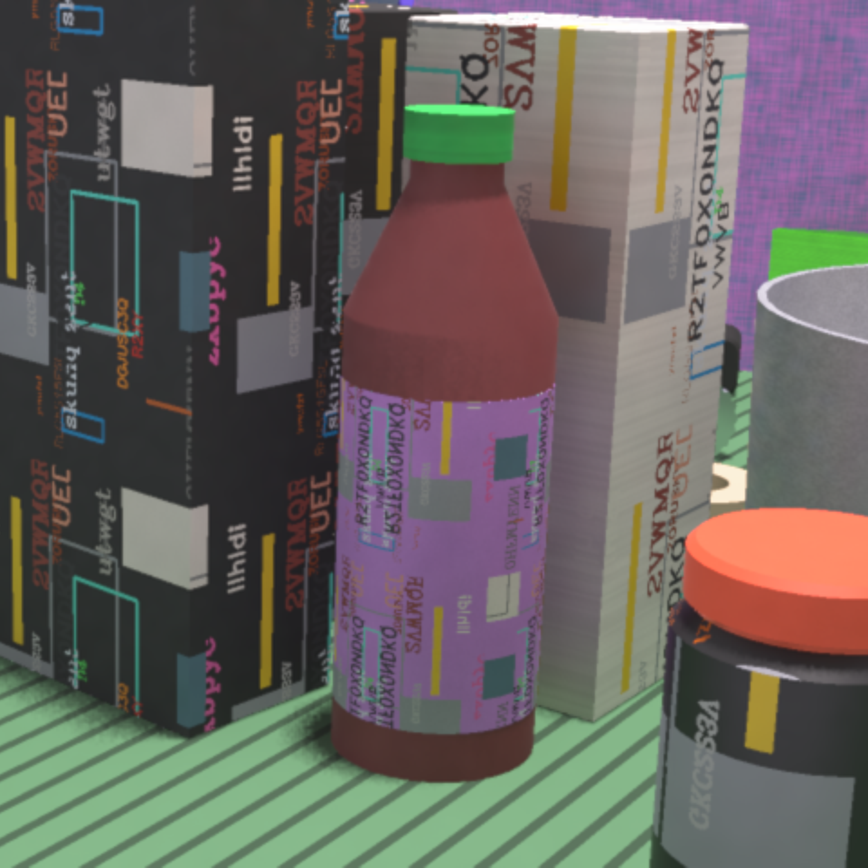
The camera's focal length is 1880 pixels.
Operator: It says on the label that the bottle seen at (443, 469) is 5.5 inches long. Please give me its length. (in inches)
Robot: 5.5 inches.
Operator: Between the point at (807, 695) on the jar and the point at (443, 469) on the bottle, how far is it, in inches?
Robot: 4.1 inches.
